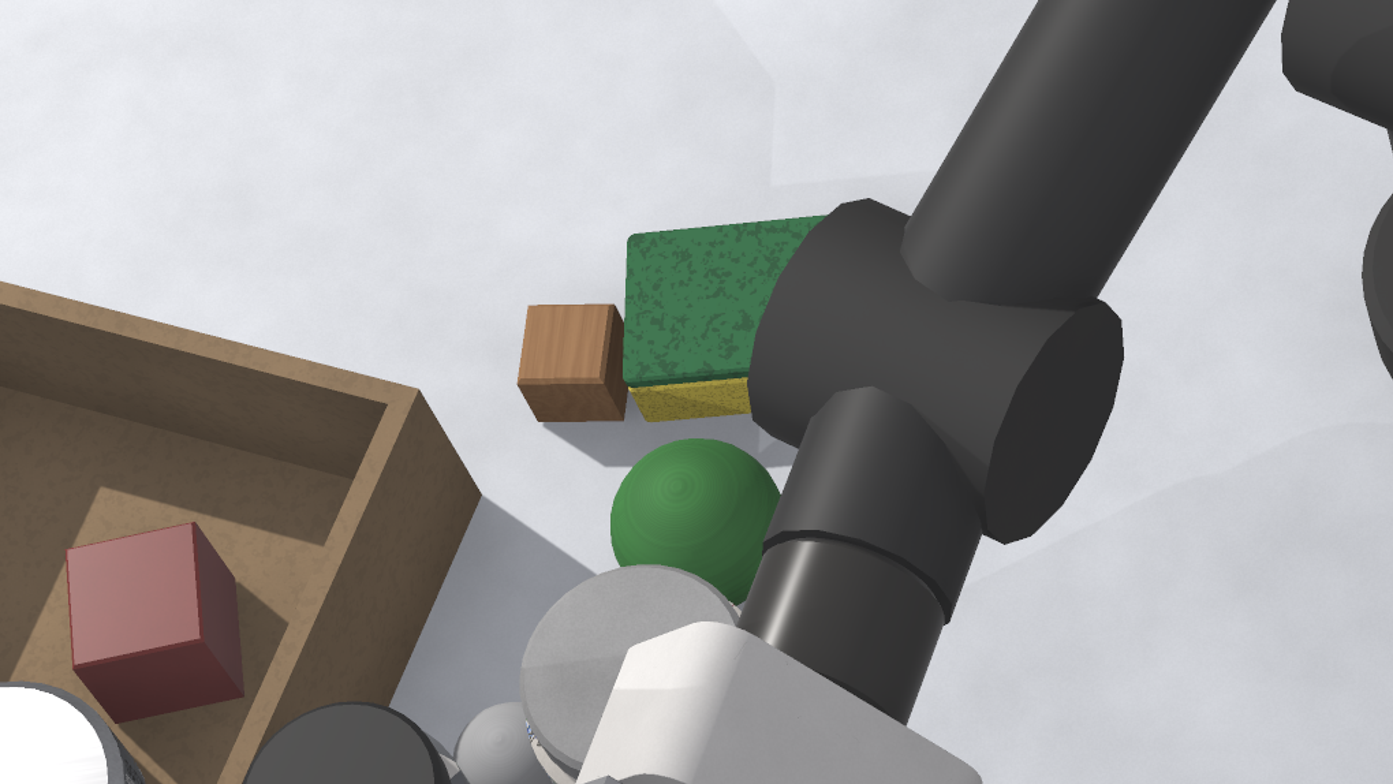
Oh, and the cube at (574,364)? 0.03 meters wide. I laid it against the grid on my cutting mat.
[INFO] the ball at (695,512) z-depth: 1.58 meters
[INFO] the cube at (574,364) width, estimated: 0.03 meters
